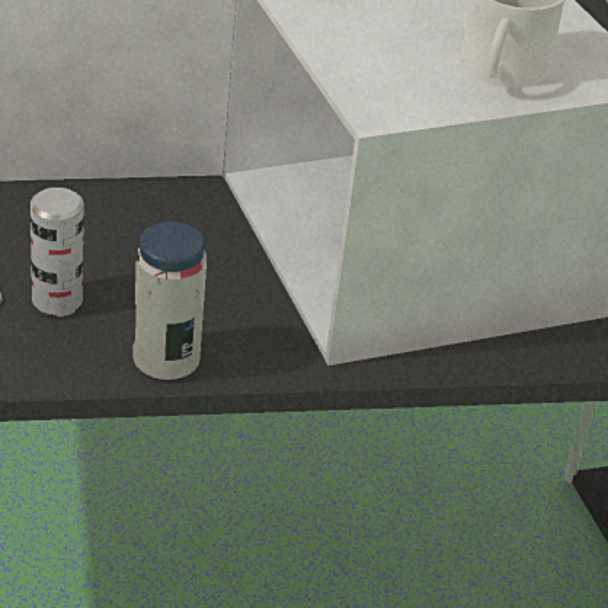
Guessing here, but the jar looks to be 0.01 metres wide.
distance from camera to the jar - 1.42 metres.
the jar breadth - 0.06 metres.
